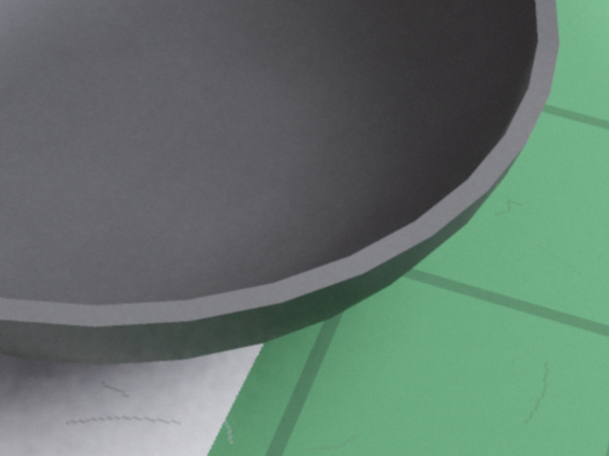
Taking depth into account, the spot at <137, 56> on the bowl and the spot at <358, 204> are 4.9 centimeters apart.
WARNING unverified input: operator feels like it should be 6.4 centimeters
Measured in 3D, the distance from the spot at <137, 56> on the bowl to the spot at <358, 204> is 4.9 centimeters.
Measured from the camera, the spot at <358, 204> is 22.1 centimeters away.
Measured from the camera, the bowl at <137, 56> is 24.5 centimeters away.
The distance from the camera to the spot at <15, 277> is 21.2 centimeters.
